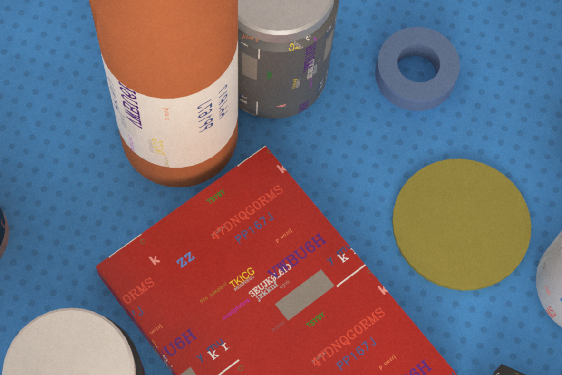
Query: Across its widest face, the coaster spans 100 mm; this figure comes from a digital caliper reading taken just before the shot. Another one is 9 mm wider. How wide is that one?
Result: 109 mm
